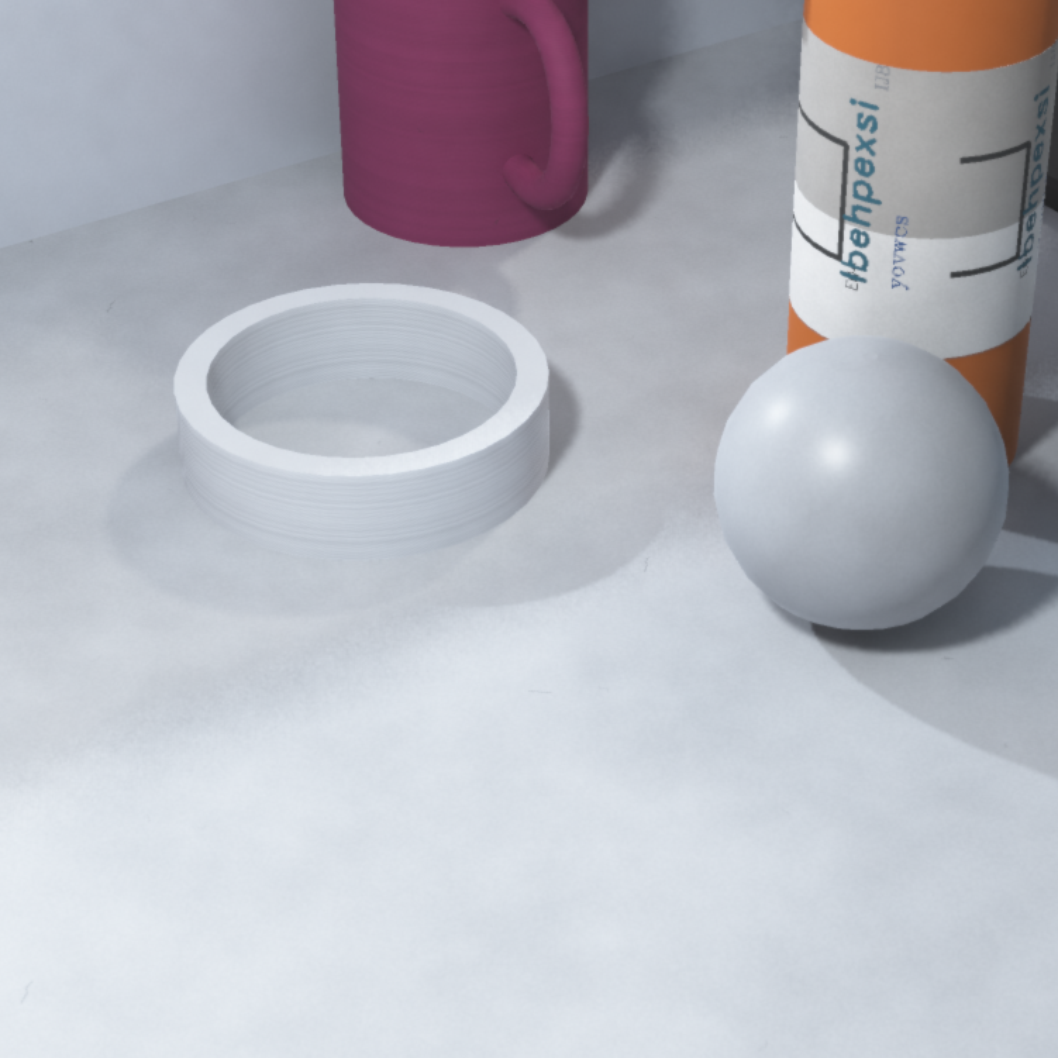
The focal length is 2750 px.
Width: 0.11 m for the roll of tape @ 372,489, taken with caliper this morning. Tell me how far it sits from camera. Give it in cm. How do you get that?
Real span ≈ 11.0 cm (your figure)
Edge pixels: (178, 421), (548, 421)
Span in the image = 548 − 178 = 370 px
Distance from the camera = focal length × real span / span in the image = 2750 × 11.0 / 370 = 81.8 cm
